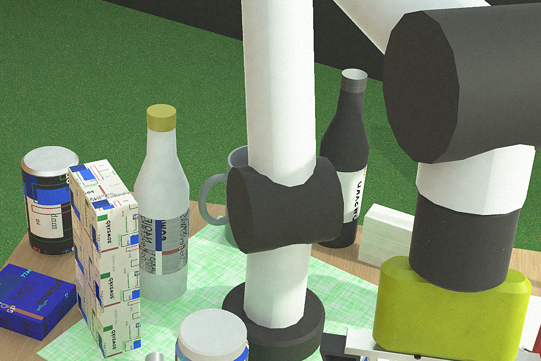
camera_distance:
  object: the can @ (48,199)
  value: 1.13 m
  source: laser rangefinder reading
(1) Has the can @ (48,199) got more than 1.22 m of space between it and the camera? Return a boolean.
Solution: False
